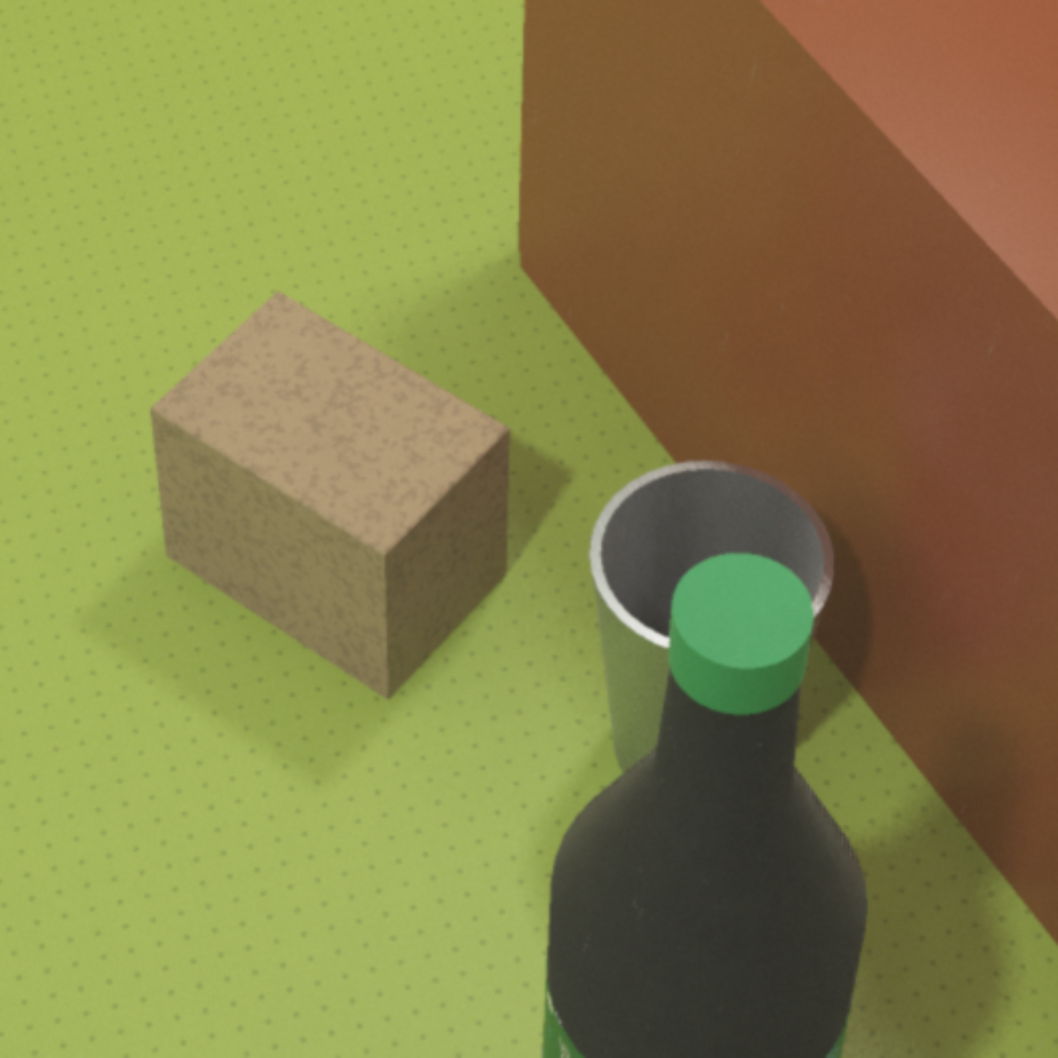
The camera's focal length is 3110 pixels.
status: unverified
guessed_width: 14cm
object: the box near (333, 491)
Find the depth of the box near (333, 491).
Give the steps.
True size ≈ 12.6 cm
Opposite edges: (174, 386), (490, 591)
Apparent size = √((490 - 174)² + (591 - 386)²) = 377 px
Depth = focal length × true size / apparent size = 3110 × 12.6 / 377 = 103.9 cm
